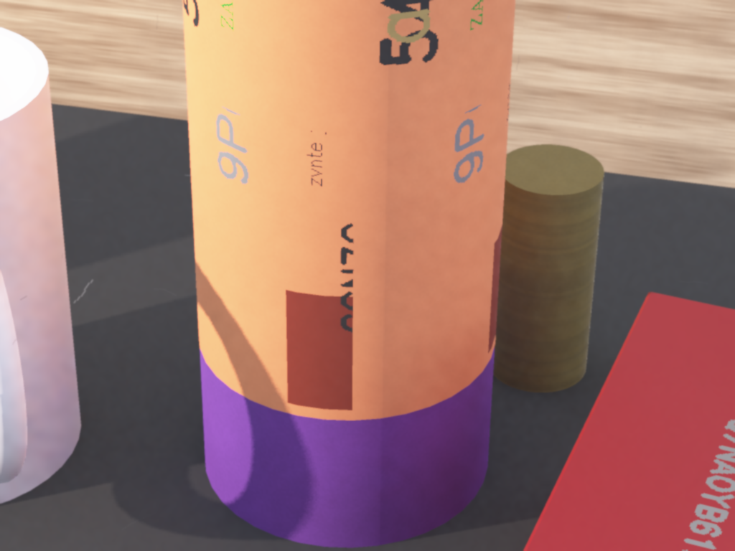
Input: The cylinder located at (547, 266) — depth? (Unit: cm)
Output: 48.7 cm.
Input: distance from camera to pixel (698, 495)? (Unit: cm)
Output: 37 cm.
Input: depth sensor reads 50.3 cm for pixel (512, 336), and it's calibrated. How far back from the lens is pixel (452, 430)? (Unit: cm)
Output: 44.7 cm.
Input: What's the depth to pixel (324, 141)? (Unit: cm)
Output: 39.1 cm.
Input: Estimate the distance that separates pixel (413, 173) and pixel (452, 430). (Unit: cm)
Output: 7.8 cm.
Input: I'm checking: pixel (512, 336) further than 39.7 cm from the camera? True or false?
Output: True.
